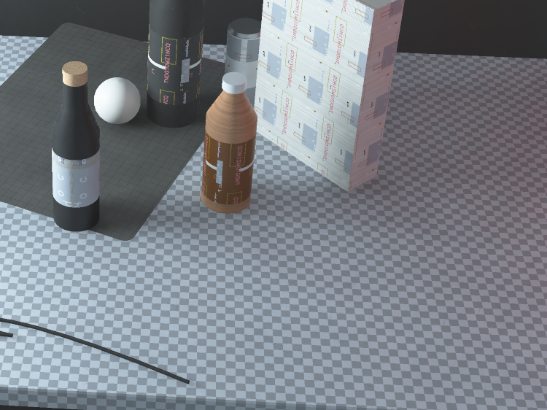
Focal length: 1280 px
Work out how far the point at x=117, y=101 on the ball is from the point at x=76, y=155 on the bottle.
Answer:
0.24 metres
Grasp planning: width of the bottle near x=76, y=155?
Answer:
0.06 metres
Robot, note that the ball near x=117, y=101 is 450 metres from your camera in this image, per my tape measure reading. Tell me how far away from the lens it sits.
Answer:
I think there's been a mix-up: it looks like 1.79 metres, not 450 metres.
